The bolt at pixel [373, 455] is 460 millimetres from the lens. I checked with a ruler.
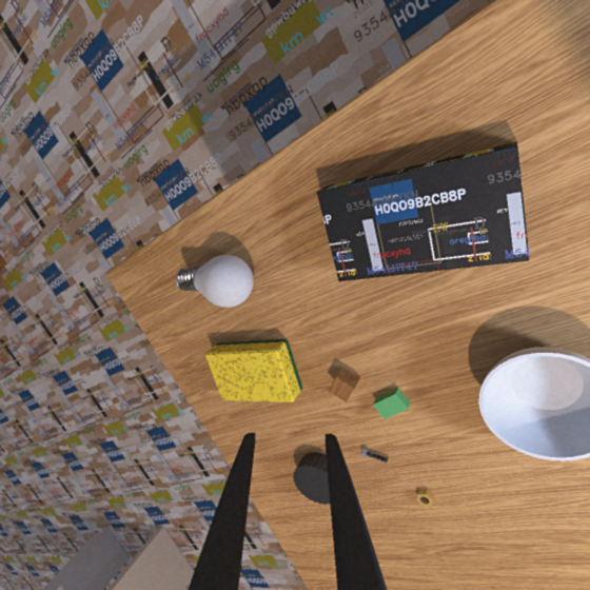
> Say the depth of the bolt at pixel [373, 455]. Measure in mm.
460 millimeters.
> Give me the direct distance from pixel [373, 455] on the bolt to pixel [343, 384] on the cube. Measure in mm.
Around 100 millimeters.
